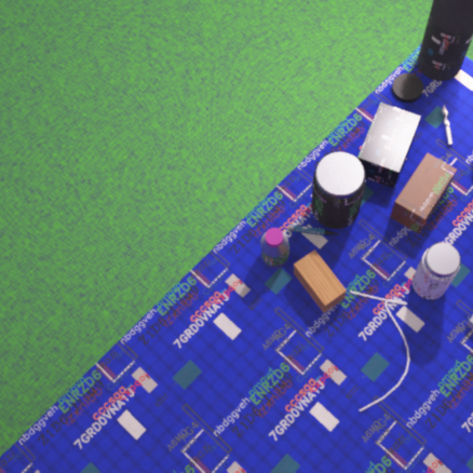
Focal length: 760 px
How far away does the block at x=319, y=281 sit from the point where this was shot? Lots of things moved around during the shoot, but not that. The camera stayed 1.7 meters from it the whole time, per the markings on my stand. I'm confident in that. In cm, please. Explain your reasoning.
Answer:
Depth = 170.0 cm (given)
So the depth is 170.0 cm.
